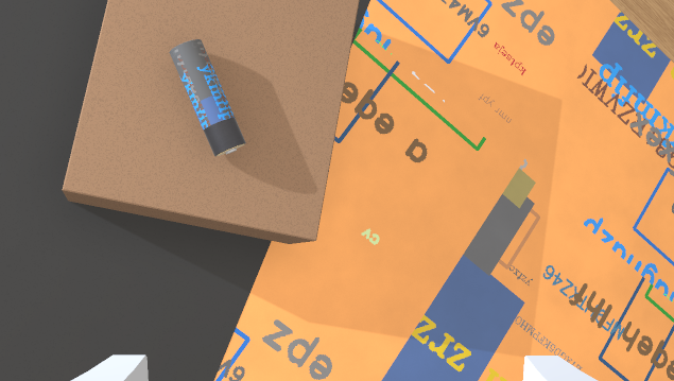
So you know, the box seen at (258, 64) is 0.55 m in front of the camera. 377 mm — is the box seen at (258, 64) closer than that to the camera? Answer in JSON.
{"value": false}

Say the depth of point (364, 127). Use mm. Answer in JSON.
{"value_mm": 669}

